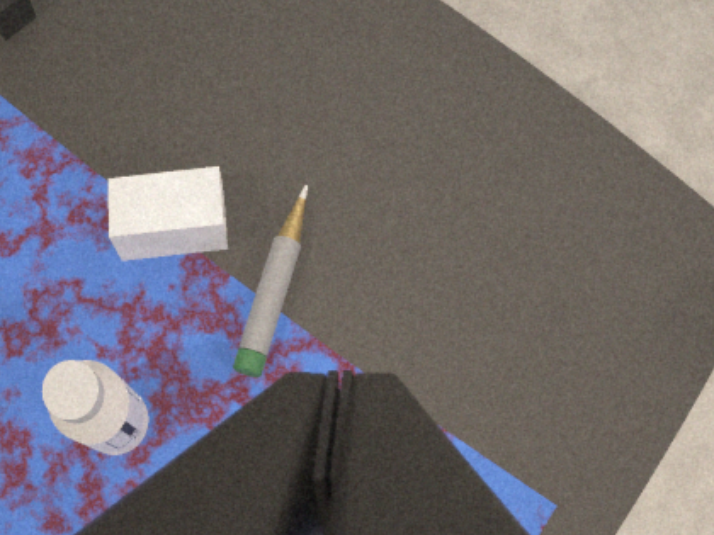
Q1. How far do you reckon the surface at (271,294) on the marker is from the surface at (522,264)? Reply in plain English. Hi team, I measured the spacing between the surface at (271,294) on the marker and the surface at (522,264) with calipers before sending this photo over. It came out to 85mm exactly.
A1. Straight-line distance, the surface at (271,294) on the marker to the surface at (522,264): 85mm.

